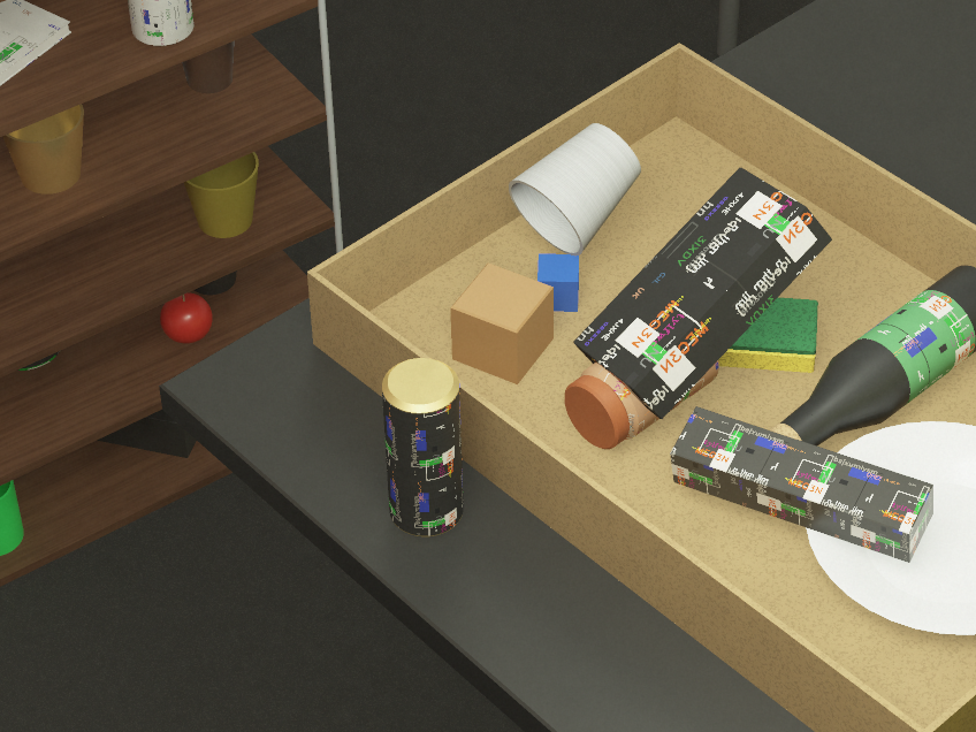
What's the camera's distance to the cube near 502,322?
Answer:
roughly 1.93 m
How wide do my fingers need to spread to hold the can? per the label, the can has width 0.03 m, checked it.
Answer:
0.03 m
